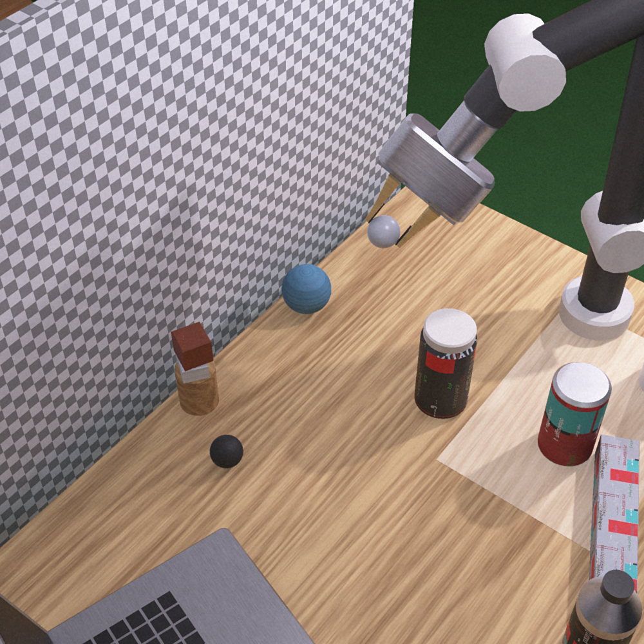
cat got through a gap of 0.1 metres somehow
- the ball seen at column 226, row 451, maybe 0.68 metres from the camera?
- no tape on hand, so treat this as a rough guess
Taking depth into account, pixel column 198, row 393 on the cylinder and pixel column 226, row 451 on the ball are 0.09 metres apart.
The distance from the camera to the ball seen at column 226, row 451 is 1.24 metres.
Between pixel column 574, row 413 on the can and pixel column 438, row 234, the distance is 0.43 metres.
